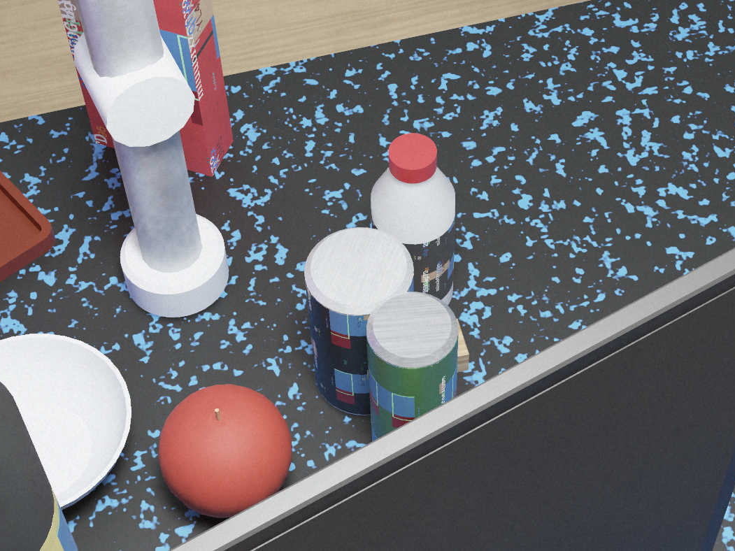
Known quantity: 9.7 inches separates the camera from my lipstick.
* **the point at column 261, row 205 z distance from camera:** 42.4 inches
